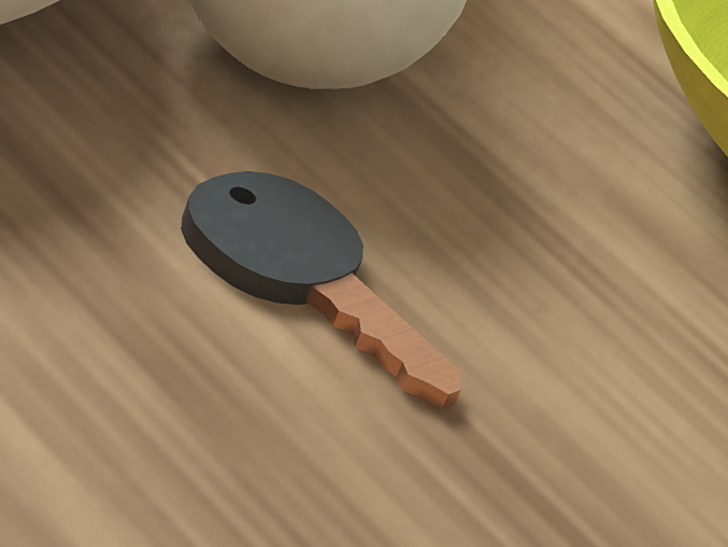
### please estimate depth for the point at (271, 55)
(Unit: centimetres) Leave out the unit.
47.5

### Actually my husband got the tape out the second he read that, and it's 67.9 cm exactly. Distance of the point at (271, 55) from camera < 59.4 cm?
no

